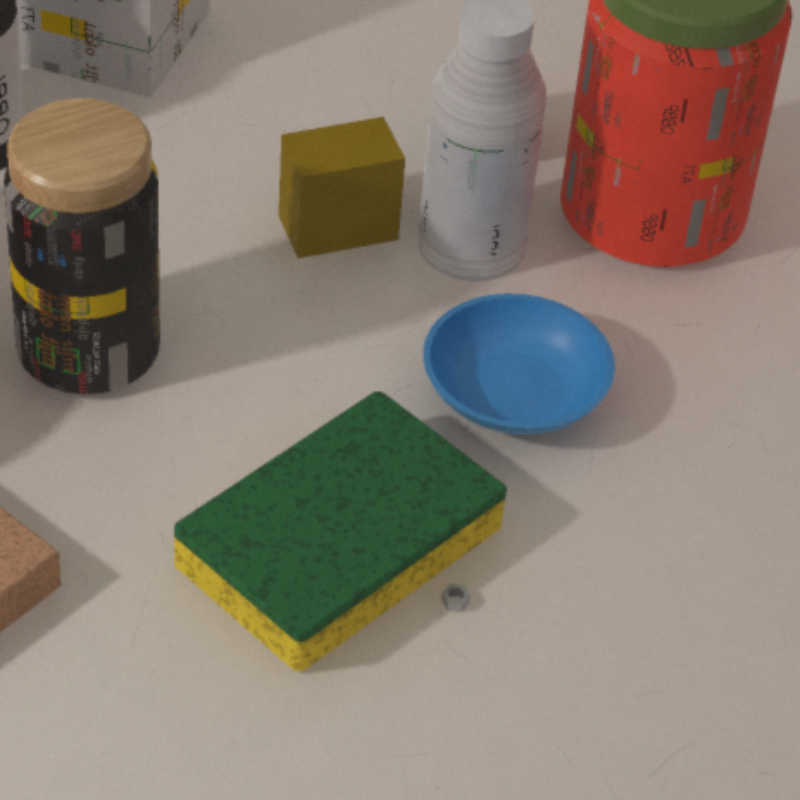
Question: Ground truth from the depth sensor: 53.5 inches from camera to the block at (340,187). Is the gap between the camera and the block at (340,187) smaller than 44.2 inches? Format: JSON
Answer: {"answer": false}

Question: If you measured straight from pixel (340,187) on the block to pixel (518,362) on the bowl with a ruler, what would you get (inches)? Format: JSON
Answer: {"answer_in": 5.7}

